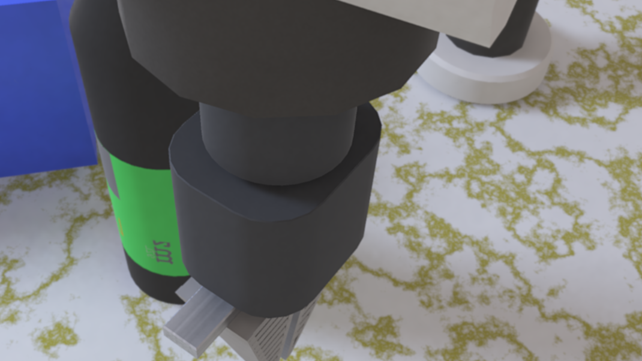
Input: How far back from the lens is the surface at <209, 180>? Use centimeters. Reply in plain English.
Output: Approximately 20.6 cm.
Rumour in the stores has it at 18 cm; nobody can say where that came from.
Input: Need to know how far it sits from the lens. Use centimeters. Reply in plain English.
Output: It's about 20.6 cm away.
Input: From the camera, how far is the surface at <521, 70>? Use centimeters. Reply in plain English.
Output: Maybe 69.1 cm.
